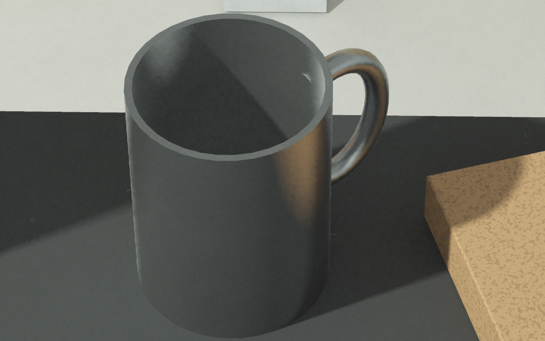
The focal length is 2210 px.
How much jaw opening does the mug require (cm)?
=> 8.7 centimetres
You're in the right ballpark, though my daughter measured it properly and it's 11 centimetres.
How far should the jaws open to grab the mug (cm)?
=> 11 centimetres
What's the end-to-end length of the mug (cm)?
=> 16.3 centimetres
